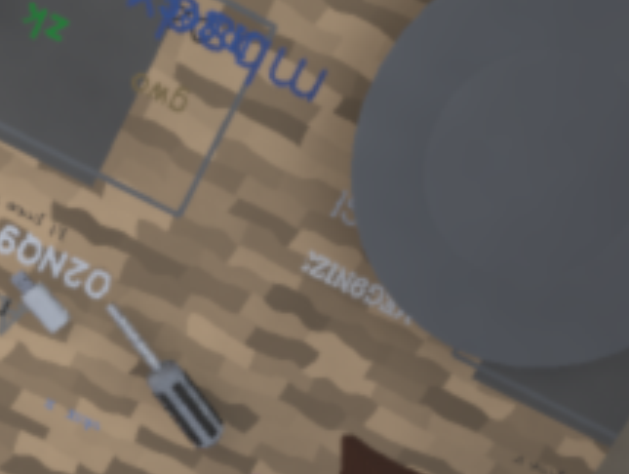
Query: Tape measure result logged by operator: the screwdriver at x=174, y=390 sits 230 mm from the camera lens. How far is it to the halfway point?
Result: That comes to 115 mm.
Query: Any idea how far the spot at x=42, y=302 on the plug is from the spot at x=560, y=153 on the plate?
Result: It comes to 235 mm.
